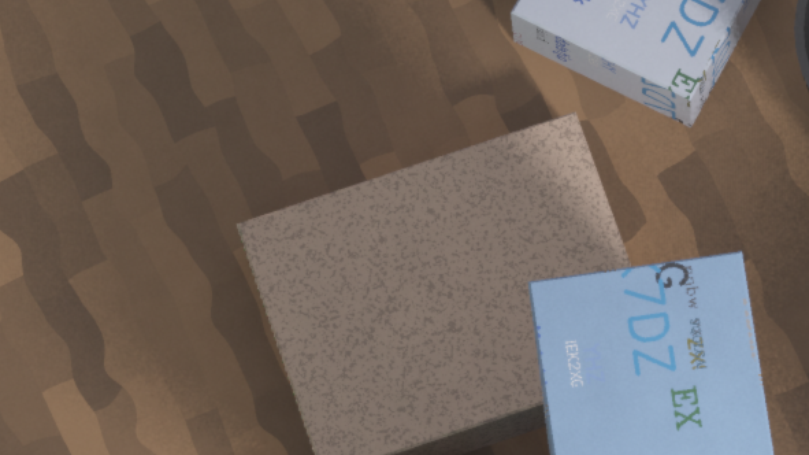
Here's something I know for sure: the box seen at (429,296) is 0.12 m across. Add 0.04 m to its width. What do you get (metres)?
0.16
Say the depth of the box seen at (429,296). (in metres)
1.59
